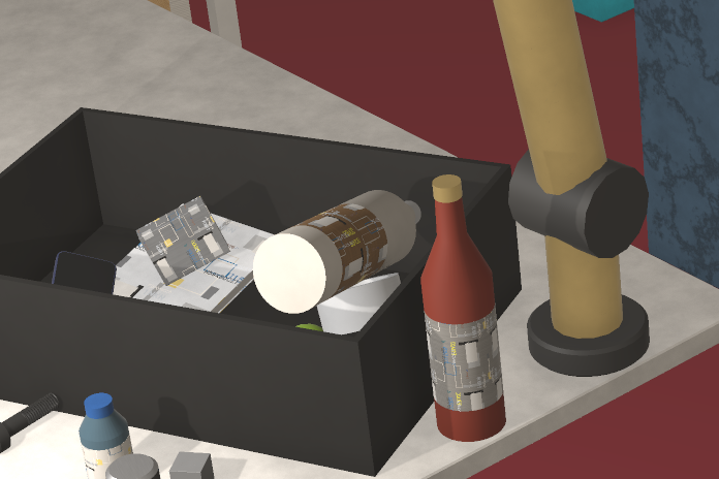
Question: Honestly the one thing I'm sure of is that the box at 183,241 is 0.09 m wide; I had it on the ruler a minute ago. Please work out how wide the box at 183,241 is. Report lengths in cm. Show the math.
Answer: Real span = 9.0 cm, as given
No estimate is needed, so the answer is 9.0 cm.
